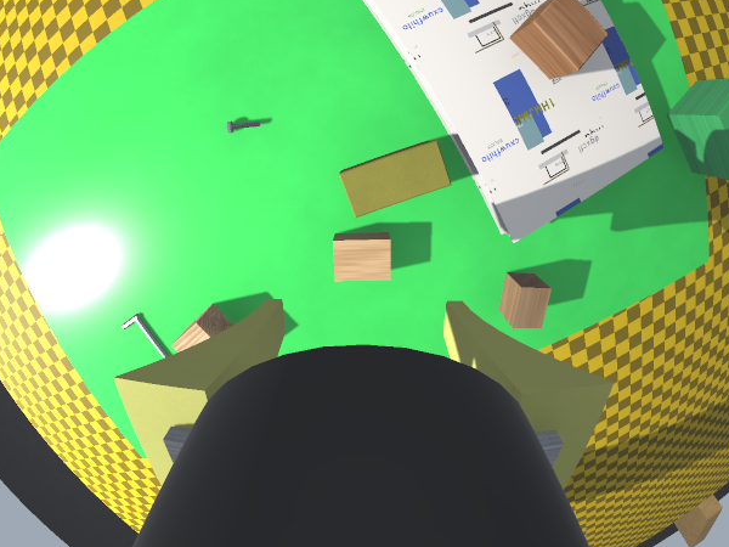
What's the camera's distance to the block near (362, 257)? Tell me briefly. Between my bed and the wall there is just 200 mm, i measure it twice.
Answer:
Seen from the camera, the block near (362, 257) lies at a depth of 212 mm.
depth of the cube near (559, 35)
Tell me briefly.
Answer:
Seen from the camera, the cube near (559, 35) lies at a depth of 134 mm.
